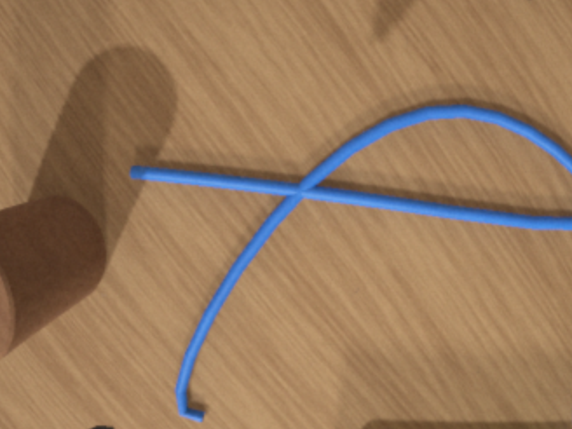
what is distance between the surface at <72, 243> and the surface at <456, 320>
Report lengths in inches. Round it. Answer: 6 inches.
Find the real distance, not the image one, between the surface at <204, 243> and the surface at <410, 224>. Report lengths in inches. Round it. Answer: 3 inches.
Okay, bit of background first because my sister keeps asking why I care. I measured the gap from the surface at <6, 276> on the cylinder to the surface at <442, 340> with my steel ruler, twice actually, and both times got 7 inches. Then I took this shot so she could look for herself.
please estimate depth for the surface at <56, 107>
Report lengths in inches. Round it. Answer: 9 inches.
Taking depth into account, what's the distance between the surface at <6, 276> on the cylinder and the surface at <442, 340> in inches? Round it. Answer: 7 inches.
